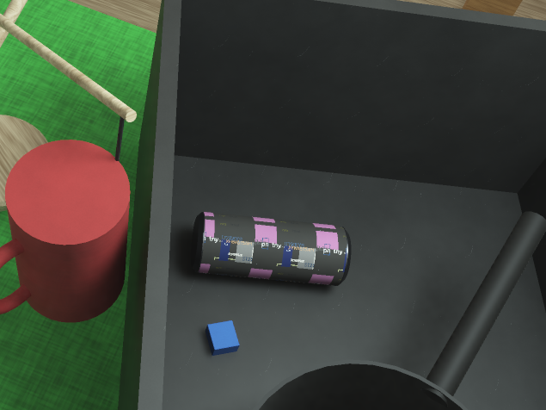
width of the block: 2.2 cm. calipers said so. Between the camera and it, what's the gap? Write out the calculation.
True span ≈ 2.2 cm (your figure)
Edges: (208, 340), (235, 335)
Apparent span = √((235 − 208)² + (340 − 335)²) = 27 px
Focal length ≈ 850 px
Depth = focal length × true span / apparent span = 850 × 2.2 / 27 = 69.3 cm
